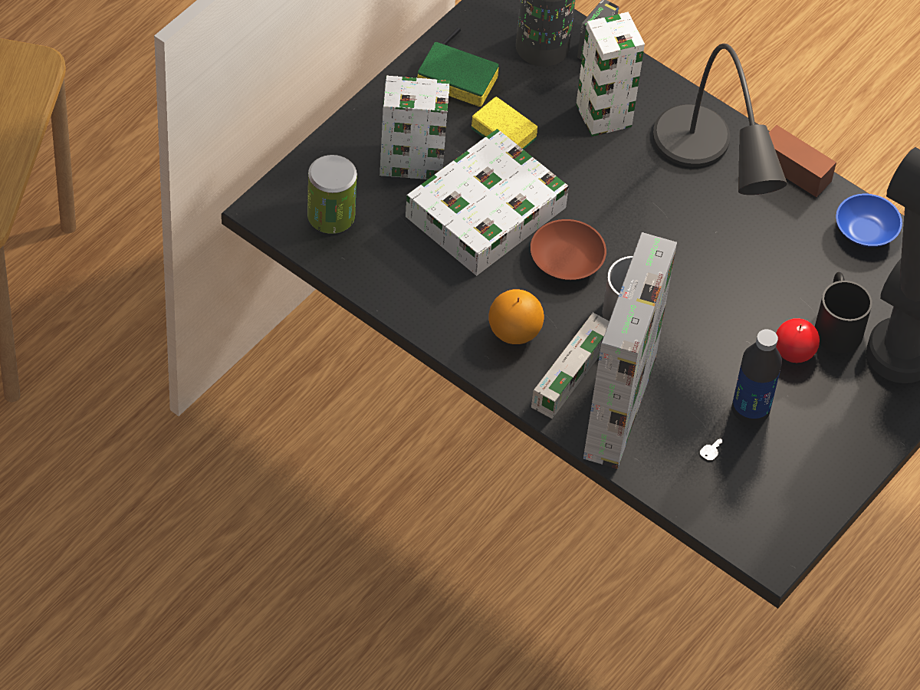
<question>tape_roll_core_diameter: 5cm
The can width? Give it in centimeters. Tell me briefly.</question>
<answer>I'd say 7cm.</answer>
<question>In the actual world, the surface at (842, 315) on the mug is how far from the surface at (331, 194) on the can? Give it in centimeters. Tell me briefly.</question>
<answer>It comes to 80cm.</answer>
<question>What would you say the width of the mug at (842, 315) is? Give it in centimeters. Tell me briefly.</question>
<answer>7cm, roughly.</answer>
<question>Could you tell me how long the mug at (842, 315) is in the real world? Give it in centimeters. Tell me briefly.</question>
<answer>My estimate is 11cm.</answer>
